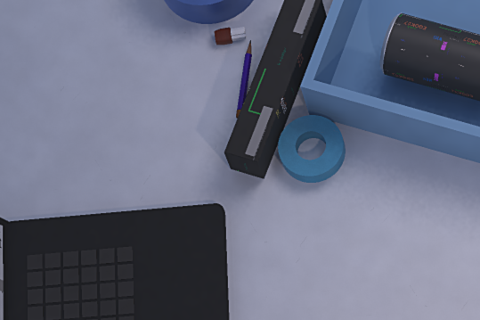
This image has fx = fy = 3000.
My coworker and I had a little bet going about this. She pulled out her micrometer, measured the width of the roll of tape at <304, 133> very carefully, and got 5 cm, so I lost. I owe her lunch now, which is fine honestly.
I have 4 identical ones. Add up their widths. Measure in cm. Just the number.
20

